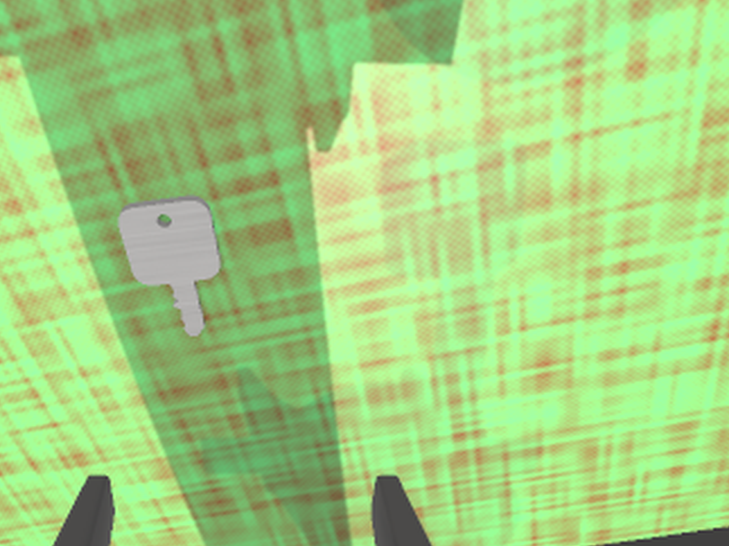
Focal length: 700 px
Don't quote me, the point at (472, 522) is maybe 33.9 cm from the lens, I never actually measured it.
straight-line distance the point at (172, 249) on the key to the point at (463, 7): 9.4 cm
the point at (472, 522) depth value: 28.1 cm
